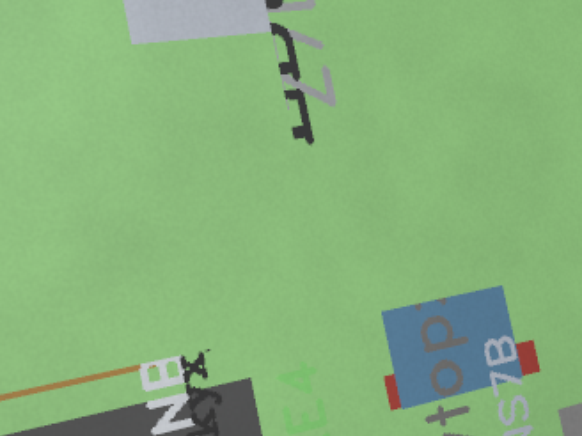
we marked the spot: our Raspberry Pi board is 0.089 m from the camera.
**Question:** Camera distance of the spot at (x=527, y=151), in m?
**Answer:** I'd say 0.173 m.

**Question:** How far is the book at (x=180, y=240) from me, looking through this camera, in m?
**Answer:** About 0.14 m from the camera.

